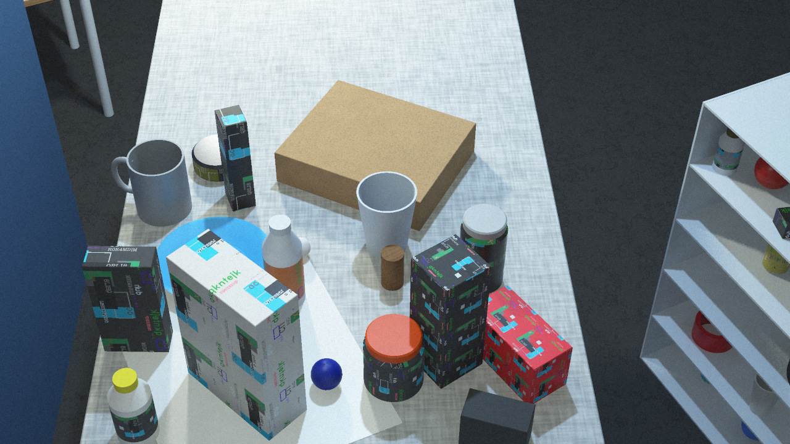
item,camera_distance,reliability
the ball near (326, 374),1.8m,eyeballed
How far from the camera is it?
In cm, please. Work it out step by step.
Real size ≈ 4.1 cm
Opposite edges: (315, 385), (337, 363)
Apparent size = sqrt((337 - 315)^2 + (385 - 363)^2) = 31 px
Focal length ≈ 1140 px
Depth = focal length * real size / apparent size = 1140 * 4.1 / 31 = 150.8 cm
